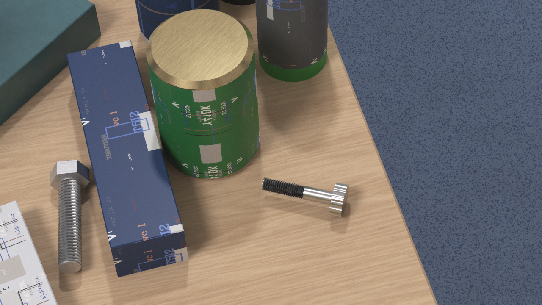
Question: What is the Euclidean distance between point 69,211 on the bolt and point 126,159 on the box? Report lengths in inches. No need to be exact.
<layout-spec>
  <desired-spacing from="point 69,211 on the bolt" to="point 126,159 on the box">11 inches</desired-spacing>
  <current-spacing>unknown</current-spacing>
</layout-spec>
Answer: 2 inches.

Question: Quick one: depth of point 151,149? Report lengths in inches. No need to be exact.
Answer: 33 inches.

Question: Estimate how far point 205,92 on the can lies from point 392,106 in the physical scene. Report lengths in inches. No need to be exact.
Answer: 44 inches.

